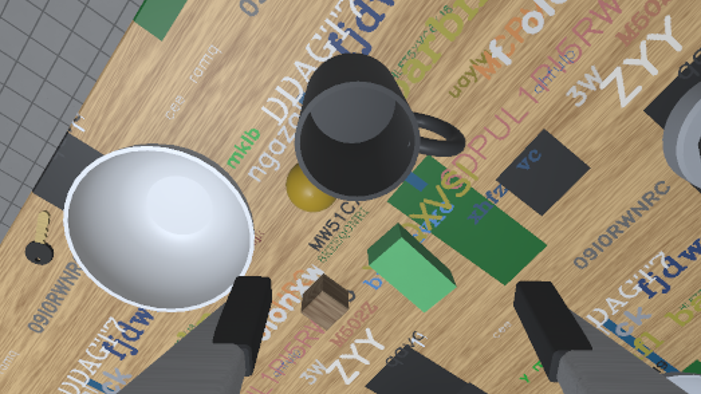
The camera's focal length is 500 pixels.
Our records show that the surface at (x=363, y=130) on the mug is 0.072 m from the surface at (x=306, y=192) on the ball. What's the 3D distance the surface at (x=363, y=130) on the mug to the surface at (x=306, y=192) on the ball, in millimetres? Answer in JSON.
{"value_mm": 72}

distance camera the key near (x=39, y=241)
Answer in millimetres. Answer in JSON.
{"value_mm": 451}

